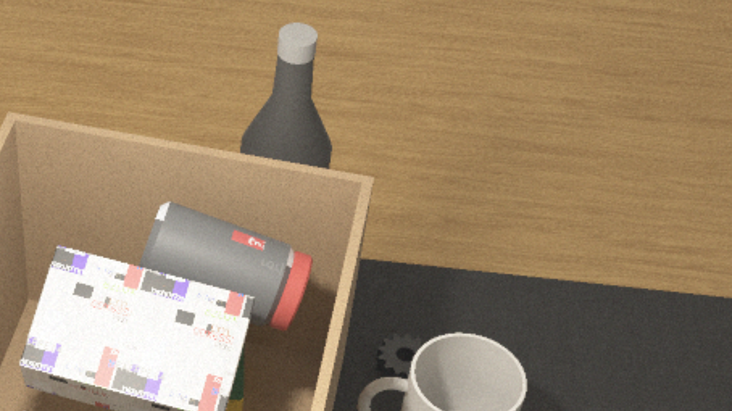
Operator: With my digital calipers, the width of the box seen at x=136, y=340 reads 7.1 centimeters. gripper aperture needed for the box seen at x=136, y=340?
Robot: 7.1 centimeters
